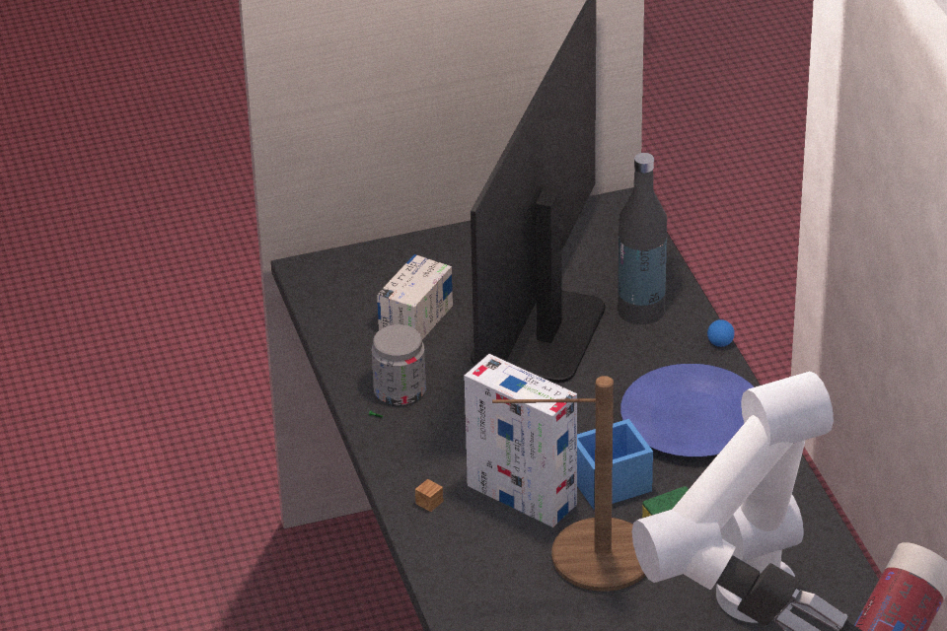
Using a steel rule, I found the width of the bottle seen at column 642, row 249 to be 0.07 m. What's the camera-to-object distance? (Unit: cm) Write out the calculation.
Physical size ≈ 7.0 cm (from the question)
Opposite edges: (618, 238), (665, 239)
Size in the image = √((665 − 618)² + (239 − 238)²) = 47 px
Focal length ≈ 2970 px
Distance = focal length × physical size / size in the image = 2970 × 7.0 / 47 = 442.3 cm
